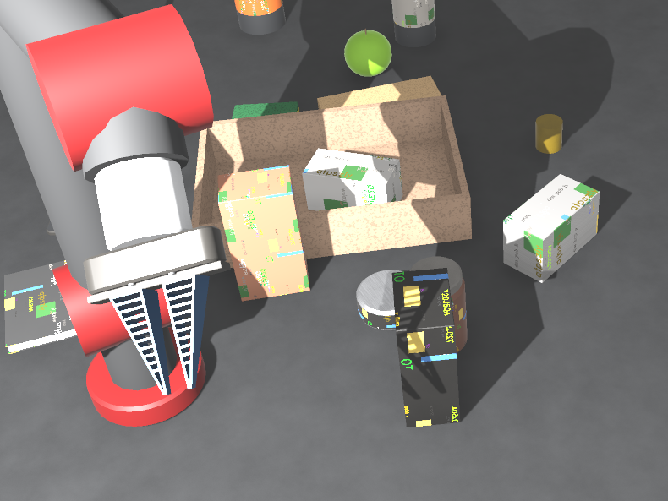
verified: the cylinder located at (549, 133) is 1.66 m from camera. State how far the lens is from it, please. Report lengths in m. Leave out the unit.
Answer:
1.66
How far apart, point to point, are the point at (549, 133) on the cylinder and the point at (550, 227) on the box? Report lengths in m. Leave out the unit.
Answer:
0.29
